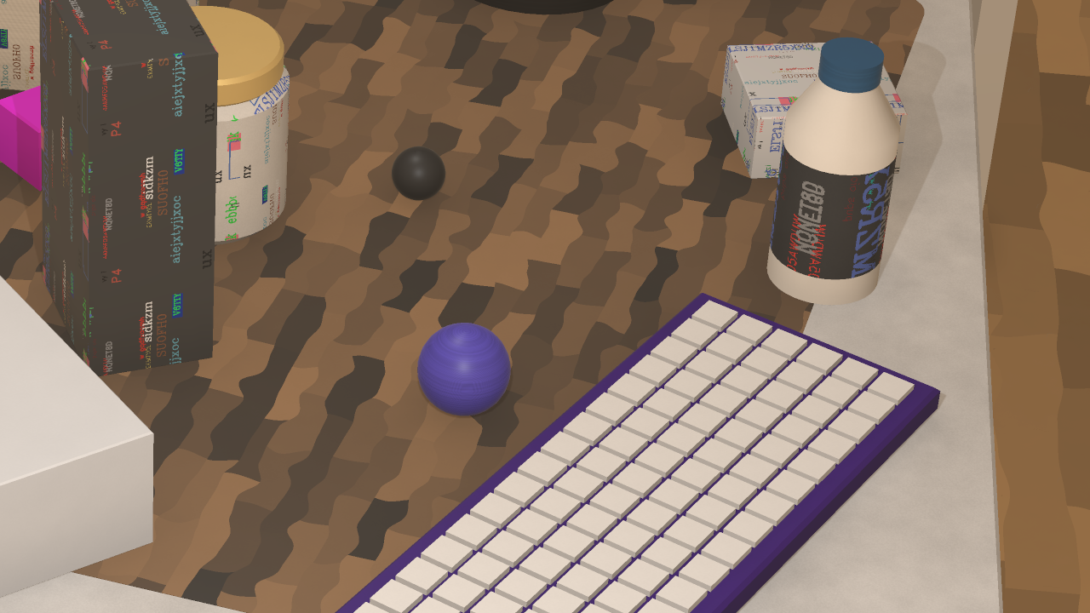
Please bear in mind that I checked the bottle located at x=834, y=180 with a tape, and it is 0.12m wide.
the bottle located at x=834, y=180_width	0.12m.
